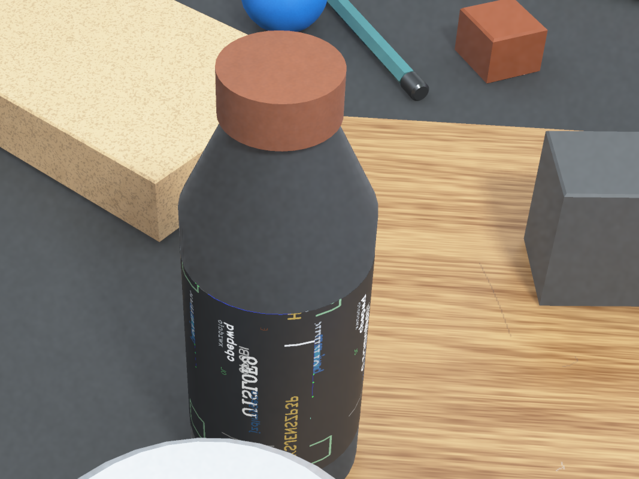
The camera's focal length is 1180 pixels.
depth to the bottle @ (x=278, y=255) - 10.9 in
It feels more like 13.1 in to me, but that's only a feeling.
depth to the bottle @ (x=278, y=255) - 10.9 in
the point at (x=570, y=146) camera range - 15.5 in
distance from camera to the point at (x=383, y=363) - 15.2 in
